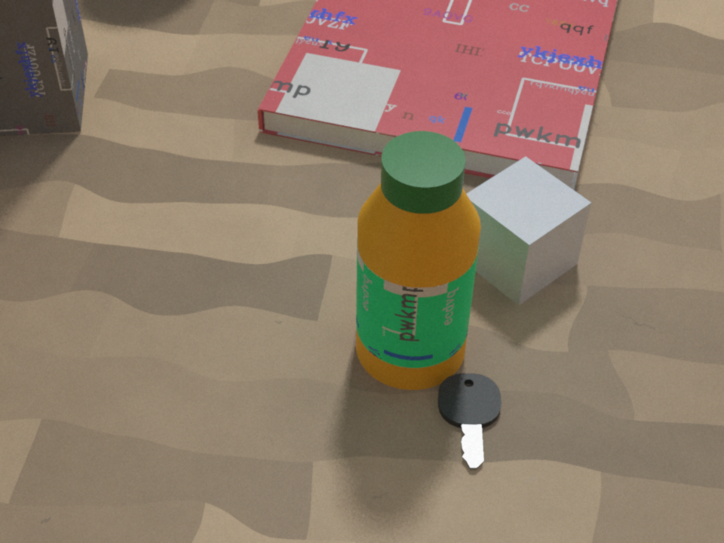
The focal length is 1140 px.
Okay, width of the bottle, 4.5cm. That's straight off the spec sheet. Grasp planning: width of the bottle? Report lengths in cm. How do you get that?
Physical size = 4.5 cm (given)
So the width is 4.5 cm.
